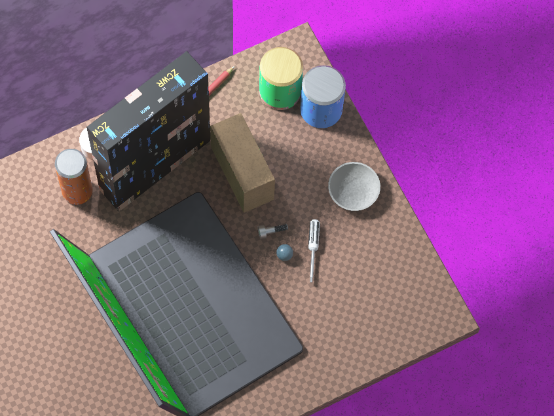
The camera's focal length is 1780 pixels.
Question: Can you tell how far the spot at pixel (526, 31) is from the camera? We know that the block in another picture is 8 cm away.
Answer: 413 cm, roughly.

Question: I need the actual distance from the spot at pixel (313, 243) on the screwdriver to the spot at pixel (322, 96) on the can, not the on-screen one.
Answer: 25 cm

